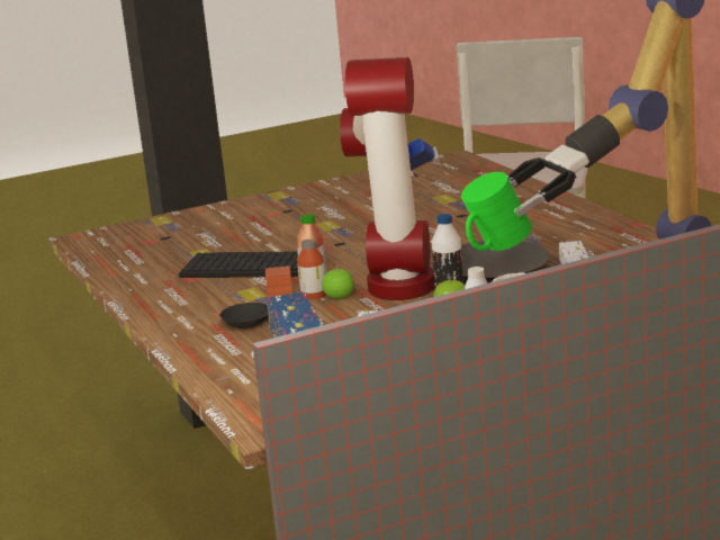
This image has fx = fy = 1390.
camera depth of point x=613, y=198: 18.8 ft.
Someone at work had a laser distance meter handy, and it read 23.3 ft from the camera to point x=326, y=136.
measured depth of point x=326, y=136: 23.3 ft.
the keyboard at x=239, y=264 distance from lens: 10.1 ft.
